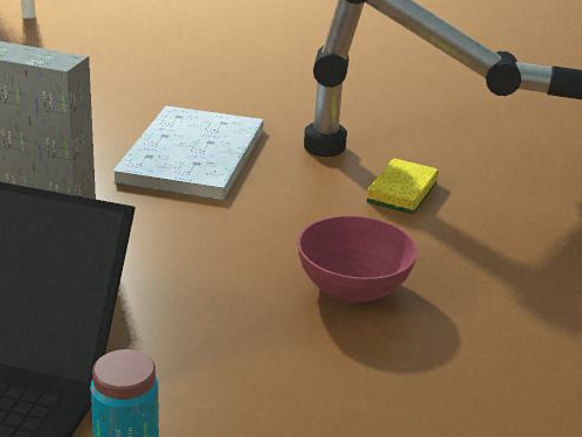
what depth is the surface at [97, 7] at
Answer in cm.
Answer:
212.9cm.
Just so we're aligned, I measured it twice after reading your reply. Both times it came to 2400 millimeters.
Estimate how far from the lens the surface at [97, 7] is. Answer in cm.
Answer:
240cm.
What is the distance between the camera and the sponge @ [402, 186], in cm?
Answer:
162.5cm.
